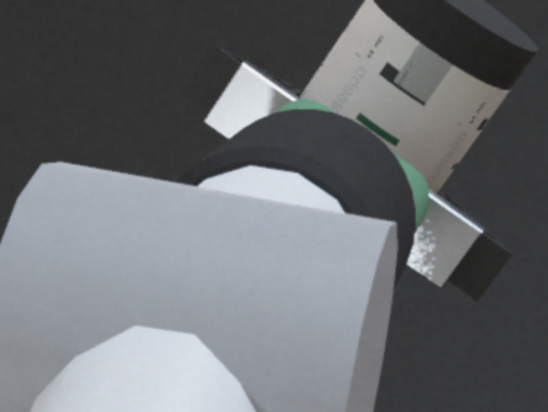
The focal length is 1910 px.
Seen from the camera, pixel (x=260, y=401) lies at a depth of 35.5 centimetres.
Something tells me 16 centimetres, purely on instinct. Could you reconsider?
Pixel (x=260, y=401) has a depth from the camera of 35.5 centimetres.
